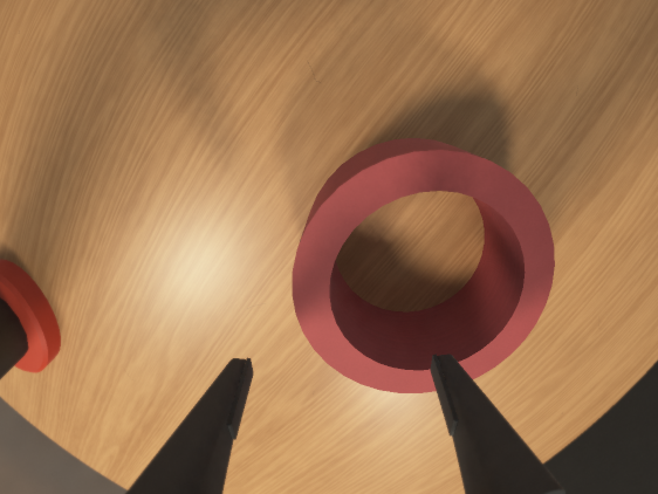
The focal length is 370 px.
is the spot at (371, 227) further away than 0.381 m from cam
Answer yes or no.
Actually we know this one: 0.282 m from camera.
no
